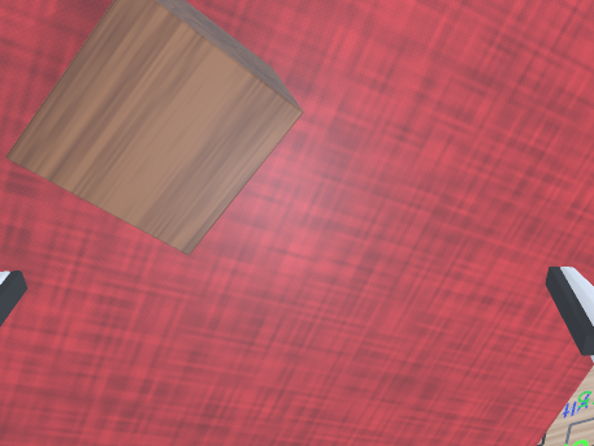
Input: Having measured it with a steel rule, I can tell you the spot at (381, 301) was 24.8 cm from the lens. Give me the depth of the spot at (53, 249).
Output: The depth is 20.6 cm.
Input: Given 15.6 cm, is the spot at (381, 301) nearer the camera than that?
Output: no
